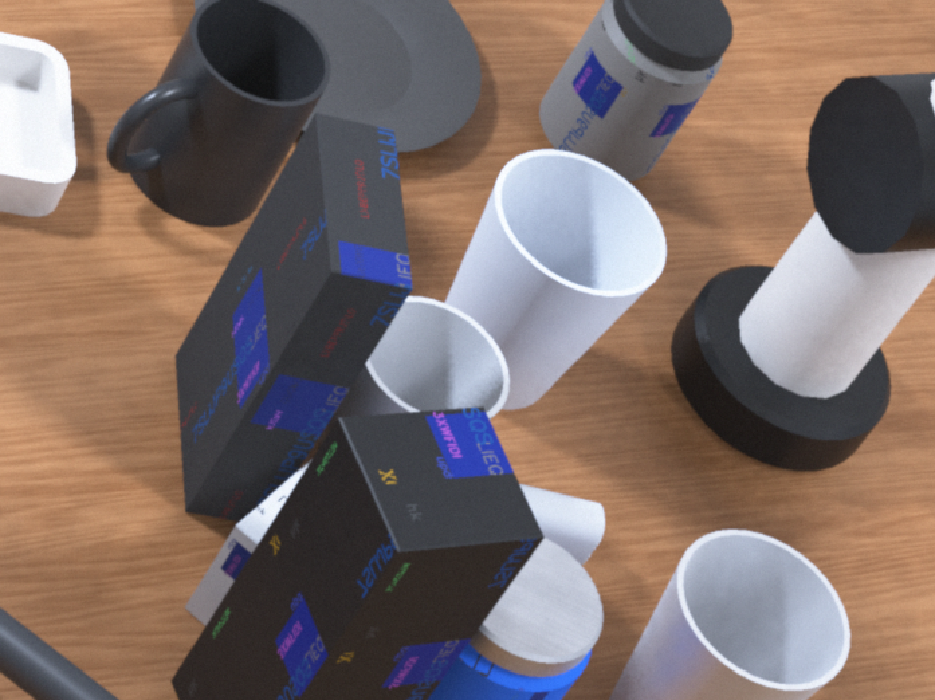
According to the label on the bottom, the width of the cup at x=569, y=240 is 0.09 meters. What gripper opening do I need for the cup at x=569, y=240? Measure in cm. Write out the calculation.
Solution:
Physical size = 9.0 cm (given)
No estimate is needed, so the answer is 9.0 cm.
